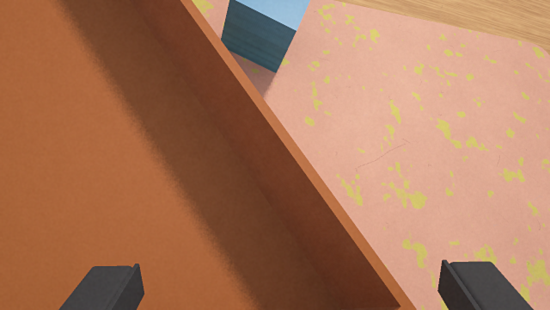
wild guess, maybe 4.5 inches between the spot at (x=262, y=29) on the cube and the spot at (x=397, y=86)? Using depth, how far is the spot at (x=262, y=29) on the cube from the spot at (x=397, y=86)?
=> approx. 3.3 inches
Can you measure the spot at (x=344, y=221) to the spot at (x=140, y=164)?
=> approx. 3.2 inches
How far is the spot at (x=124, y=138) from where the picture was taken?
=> approx. 5.6 inches
